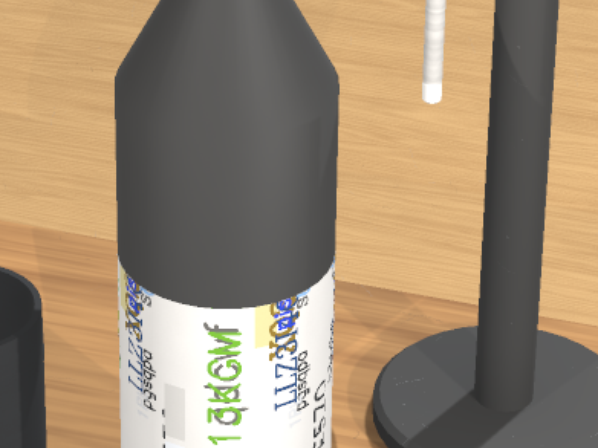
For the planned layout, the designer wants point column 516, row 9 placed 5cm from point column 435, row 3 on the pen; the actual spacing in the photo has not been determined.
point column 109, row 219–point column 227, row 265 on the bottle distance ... 157cm.
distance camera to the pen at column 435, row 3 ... 119cm.
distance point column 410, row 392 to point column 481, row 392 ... 3cm.
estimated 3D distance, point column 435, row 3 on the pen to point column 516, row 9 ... 9cm.
